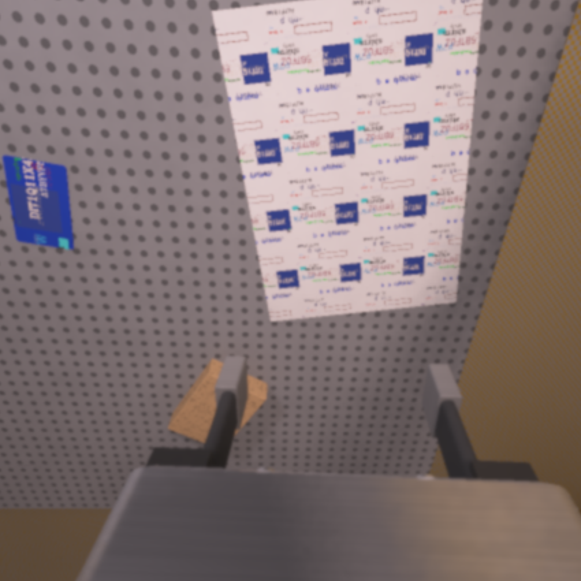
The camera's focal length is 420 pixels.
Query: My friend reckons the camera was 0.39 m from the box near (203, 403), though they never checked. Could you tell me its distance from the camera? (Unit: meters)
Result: 0.514 m
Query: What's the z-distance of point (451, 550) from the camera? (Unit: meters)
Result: 0.07 m
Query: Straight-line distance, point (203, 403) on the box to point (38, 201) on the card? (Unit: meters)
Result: 0.276 m
